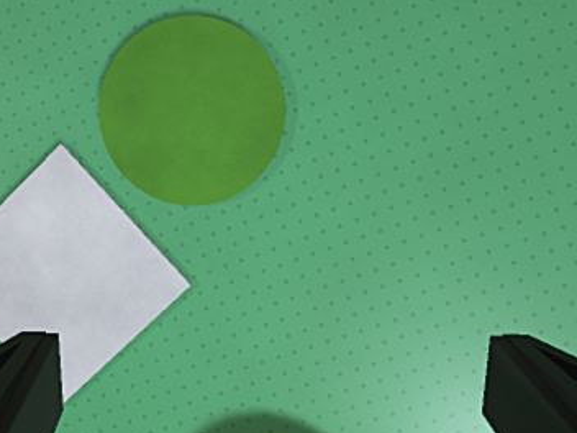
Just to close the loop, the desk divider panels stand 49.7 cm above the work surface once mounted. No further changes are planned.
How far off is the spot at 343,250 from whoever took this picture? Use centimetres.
30.4 cm
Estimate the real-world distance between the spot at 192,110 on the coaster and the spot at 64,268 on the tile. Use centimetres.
10.6 cm
